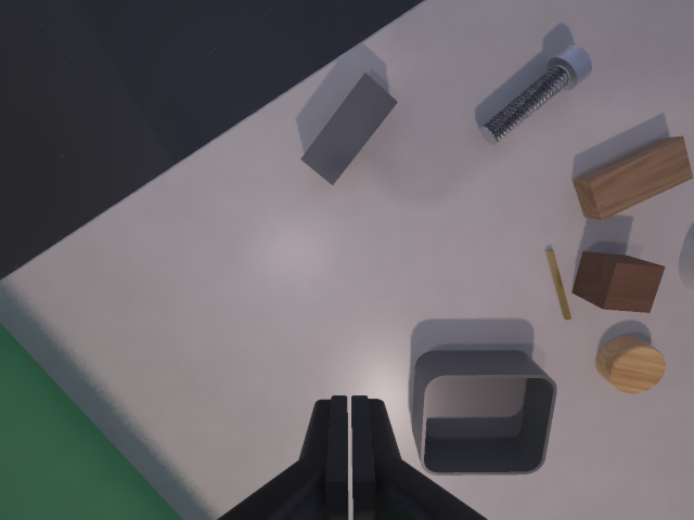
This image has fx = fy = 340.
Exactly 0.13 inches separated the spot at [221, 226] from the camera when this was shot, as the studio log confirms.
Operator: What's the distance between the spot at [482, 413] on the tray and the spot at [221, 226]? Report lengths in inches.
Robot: 13.5 inches.
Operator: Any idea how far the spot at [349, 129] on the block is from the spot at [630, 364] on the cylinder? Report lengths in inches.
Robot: 14.1 inches.
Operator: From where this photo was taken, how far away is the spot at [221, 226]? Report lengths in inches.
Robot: I think there's been a mix-up: it looks like 12.9 inches, not 0.13 inches.
